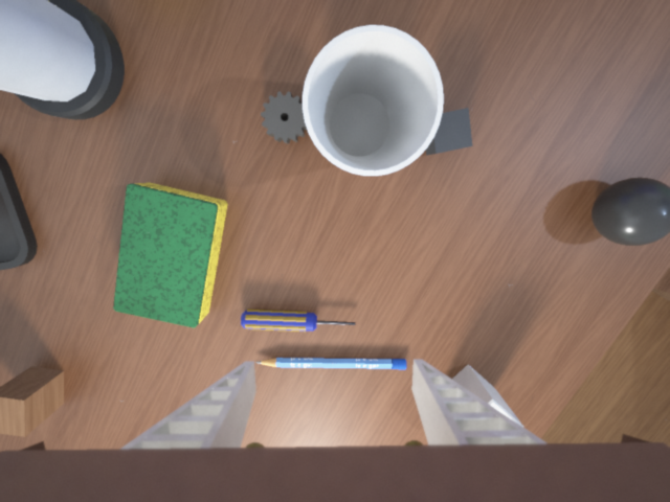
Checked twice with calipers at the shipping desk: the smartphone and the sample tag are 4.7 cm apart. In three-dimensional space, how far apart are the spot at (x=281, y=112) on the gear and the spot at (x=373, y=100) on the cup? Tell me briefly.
Estimated: 7.8 cm.

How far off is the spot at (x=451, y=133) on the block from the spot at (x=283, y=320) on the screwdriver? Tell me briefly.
Straight line: 21.5 cm.

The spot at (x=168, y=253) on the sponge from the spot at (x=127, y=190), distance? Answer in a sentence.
I'd say 5.8 cm.

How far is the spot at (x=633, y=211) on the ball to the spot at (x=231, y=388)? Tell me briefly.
About 31.6 cm, straight-line.

